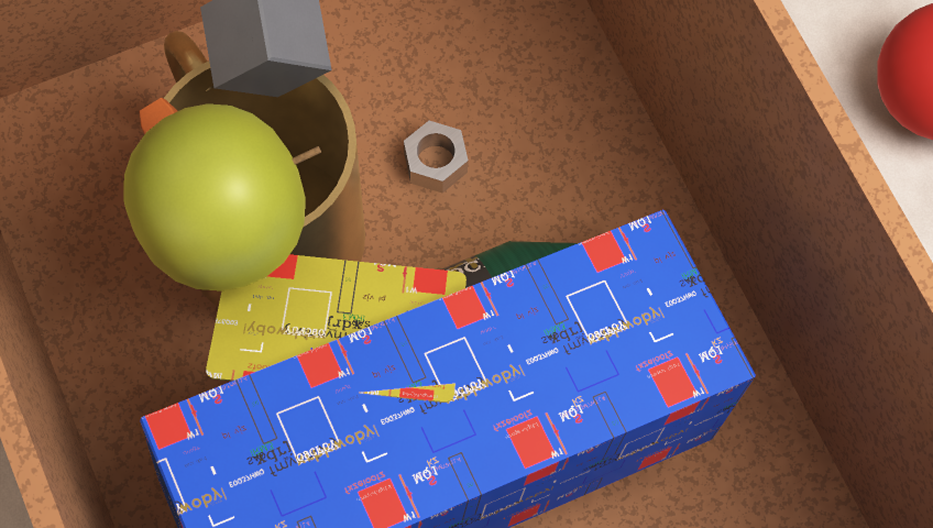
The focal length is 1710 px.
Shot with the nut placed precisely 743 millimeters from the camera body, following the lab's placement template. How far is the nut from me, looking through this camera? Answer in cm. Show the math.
Depth ≈ 74.3 cm (as stated)
There's nothing to calculate: the depth is 74.3 cm.
